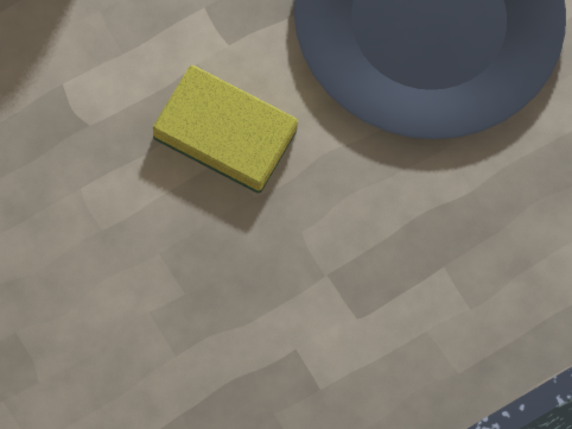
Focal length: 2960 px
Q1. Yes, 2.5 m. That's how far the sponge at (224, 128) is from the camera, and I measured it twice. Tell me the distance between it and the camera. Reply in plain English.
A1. Depth: 2.5 m.

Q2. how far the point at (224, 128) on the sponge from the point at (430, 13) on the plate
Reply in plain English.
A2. 0.21 m

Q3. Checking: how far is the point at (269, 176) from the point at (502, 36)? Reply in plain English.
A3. 0.24 m

